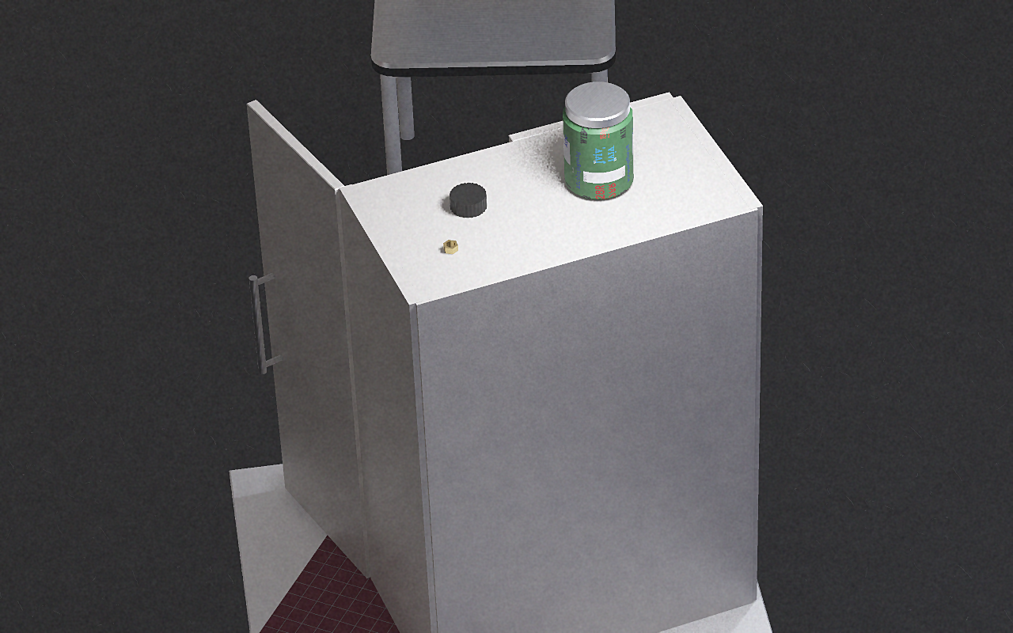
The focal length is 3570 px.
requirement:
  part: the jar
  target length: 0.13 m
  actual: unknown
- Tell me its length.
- About 0.14 m, I think.
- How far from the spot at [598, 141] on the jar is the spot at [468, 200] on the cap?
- 0.18 m
